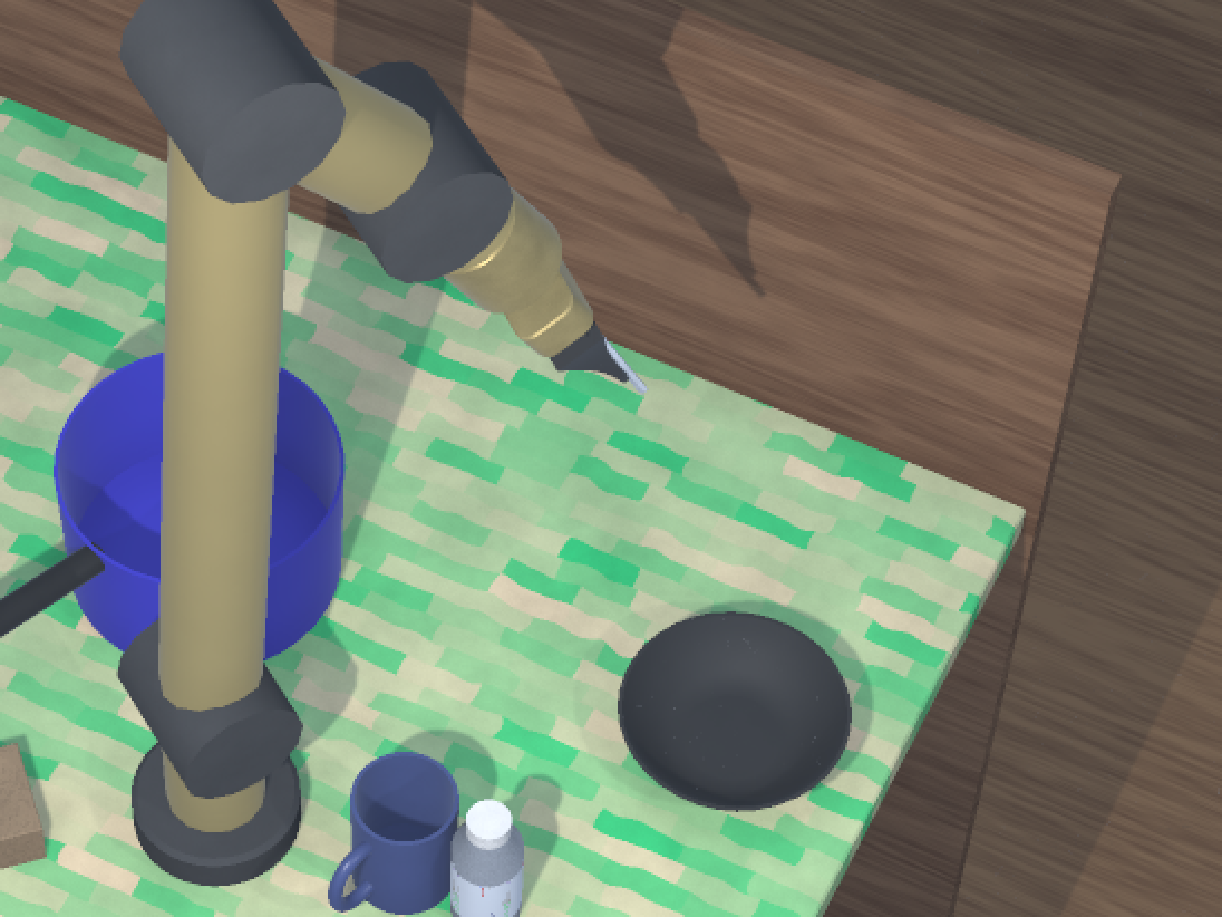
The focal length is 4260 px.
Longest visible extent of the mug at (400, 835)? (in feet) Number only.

0.4

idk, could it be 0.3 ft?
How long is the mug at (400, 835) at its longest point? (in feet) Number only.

0.4

